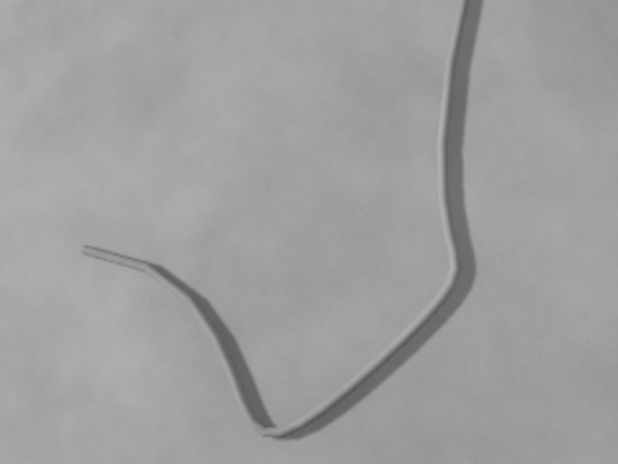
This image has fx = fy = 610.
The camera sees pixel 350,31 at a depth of 23 centimetres.
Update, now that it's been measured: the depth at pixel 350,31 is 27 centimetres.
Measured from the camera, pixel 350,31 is 27 centimetres away.
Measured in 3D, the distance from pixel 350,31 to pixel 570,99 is 10.4 centimetres.
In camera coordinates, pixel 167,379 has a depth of 25.4 centimetres.
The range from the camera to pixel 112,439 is 25.4 centimetres.
